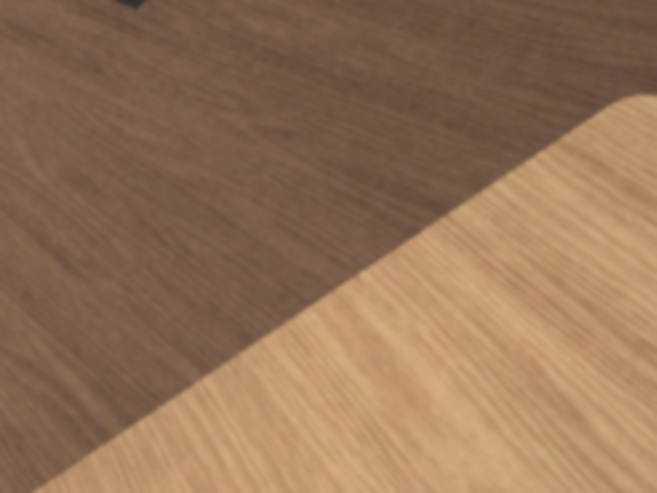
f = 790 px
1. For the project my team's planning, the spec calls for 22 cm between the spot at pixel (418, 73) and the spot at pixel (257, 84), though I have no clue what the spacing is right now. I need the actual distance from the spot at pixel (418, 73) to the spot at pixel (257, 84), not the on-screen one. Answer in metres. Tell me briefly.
Roughly 0.325 meters.
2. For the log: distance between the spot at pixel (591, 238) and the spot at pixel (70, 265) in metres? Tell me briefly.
Around 1.332 meters, point to point.
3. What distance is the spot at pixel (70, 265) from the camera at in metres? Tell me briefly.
The depth is 1.486 meters.
